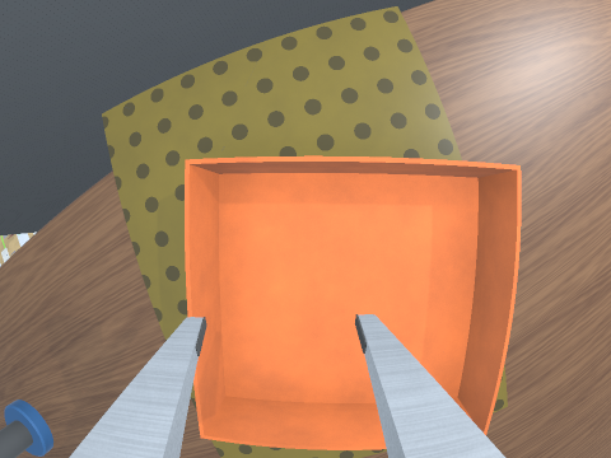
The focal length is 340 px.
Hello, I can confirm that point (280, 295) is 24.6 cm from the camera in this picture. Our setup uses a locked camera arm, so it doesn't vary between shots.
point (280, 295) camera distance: 24.6 cm
